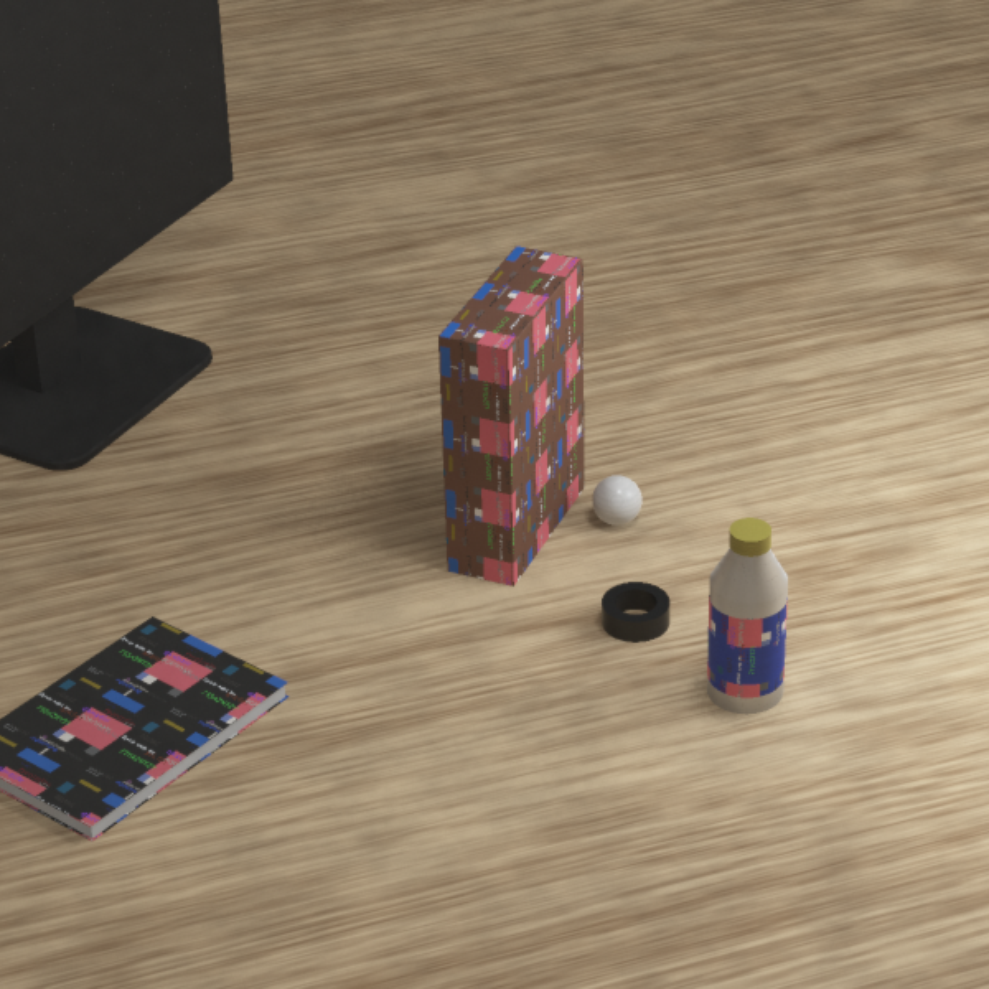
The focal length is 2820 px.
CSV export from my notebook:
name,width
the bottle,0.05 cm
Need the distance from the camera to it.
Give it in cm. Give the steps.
0.05 cm can't be right, so I'll go by the picture.
Actual span ~ 5.4 cm
Edges: (710, 614), (786, 616)
Span in pixels = sqrt((786 - 710)**2 + (616 - 614)**2) = 76 px
Distance from the camera = focal length * actual span / span in pixels = 2820 * 5.4 / 76 = 200.4 cm
